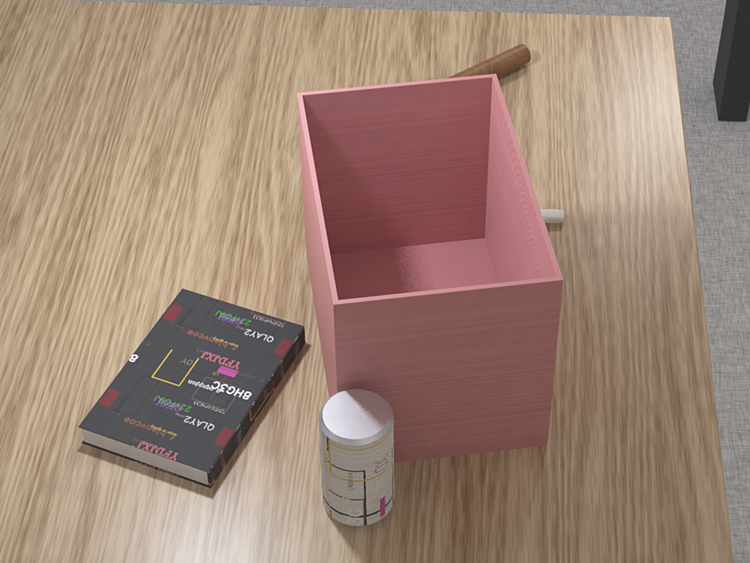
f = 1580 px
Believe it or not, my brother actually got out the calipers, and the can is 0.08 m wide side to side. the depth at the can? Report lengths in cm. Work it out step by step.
Actual size ~ 8.0 cm, as given
Edge pixels: (320, 457), (393, 457)
Size in pixels = 393 - 320 = 73 px
Distance = focal length * actual size / size in pixels = 1580 * 8.0 / 73 = 173.2 cm
